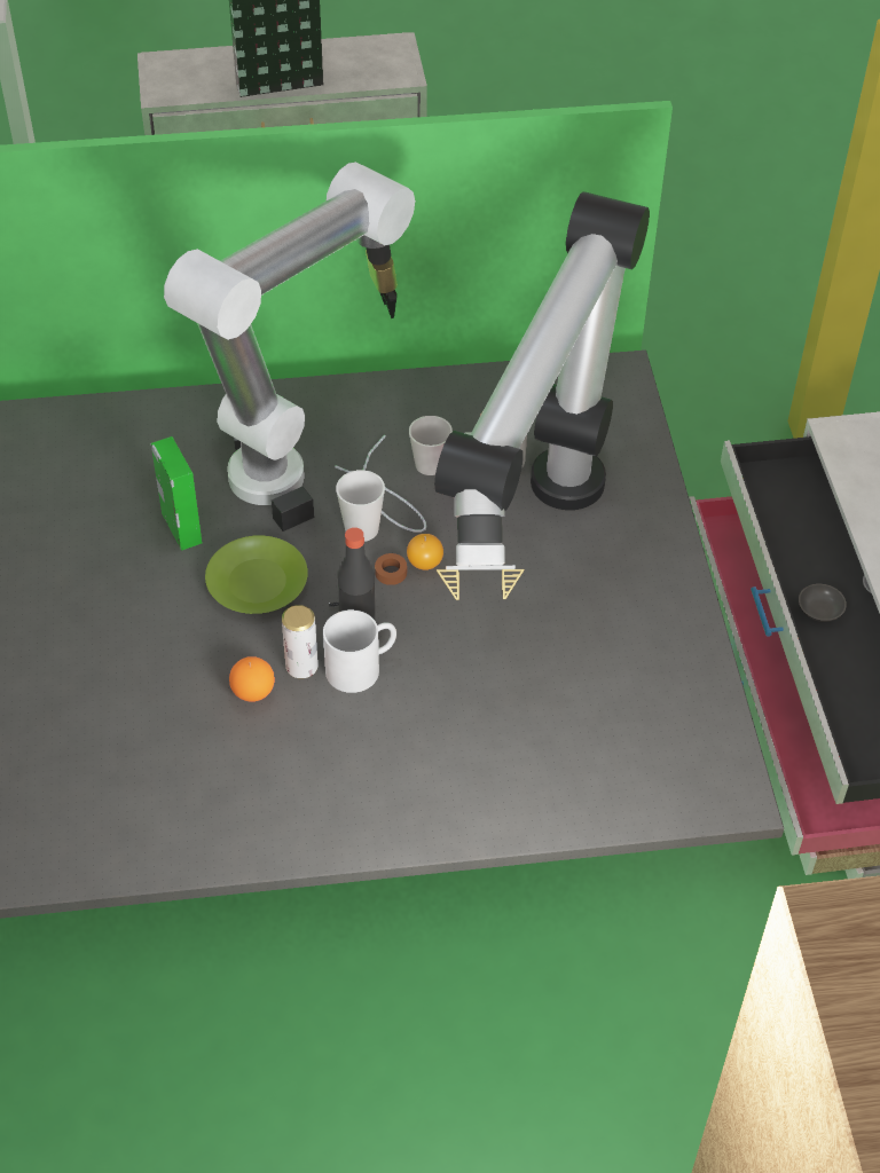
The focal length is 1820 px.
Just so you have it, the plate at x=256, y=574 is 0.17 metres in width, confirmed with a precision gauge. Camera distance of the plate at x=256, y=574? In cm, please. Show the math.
True span = 17.0 cm (your figure)
Opposite edges: (205, 575), (306, 575)
Apparent span = 306 - 205 = 101 px
Depth = focal length · true span / apparent span = 1820 · 17.0 / 101 = 306.3 cm
